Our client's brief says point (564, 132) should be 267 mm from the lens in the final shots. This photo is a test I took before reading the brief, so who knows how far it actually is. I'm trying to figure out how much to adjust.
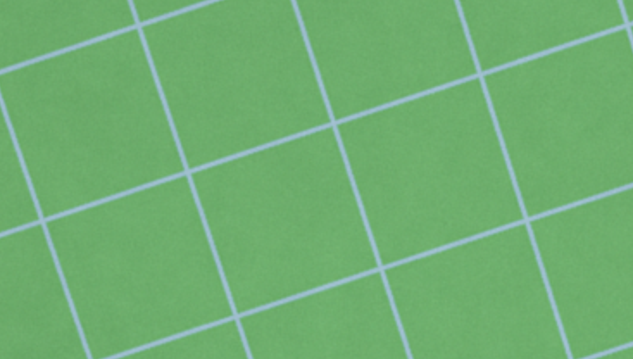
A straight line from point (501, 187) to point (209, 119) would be 72 mm long.
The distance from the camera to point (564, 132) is 270 mm.
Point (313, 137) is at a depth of 264 mm.
